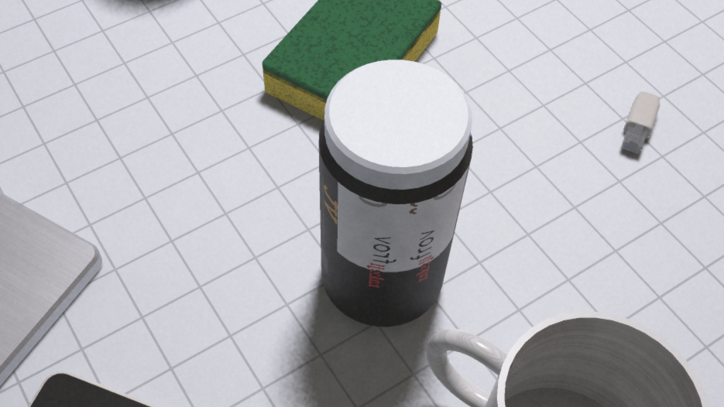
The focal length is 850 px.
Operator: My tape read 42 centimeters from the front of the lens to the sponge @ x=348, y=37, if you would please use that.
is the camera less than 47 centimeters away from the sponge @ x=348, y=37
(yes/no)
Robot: yes
